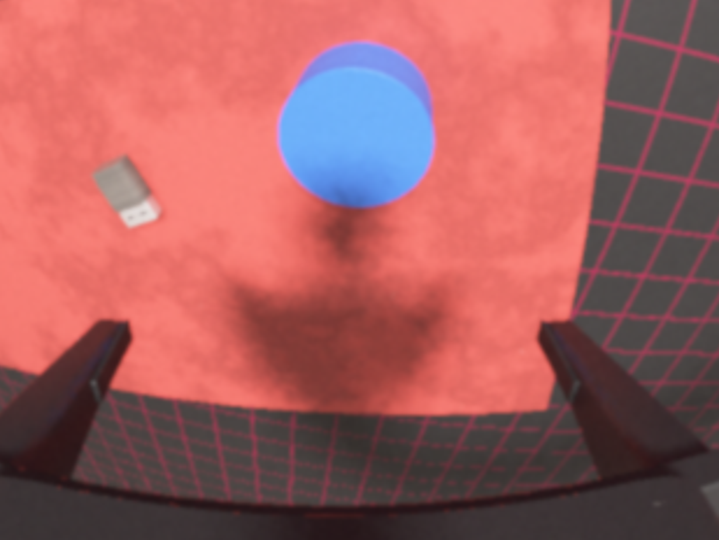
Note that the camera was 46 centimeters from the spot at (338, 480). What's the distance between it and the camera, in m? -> 0.46 m
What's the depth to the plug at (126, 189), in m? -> around 0.252 m
